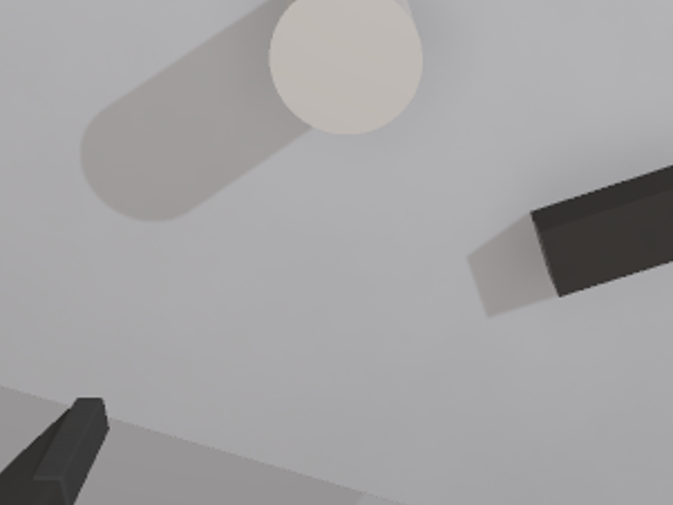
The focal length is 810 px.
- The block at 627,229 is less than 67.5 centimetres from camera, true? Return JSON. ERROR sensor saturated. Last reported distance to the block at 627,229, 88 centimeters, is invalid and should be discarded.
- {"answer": true}
